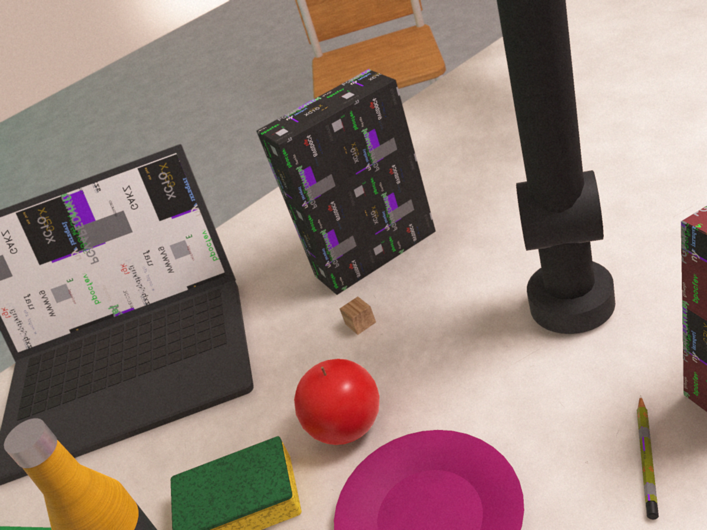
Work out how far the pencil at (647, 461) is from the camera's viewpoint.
625 mm.
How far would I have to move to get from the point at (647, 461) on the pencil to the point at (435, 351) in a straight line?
246 mm.
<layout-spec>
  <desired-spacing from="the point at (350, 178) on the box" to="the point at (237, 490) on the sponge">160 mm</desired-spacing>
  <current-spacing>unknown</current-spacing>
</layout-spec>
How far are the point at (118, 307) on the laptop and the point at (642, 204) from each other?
669 mm.
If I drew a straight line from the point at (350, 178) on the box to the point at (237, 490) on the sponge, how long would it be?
365 mm.
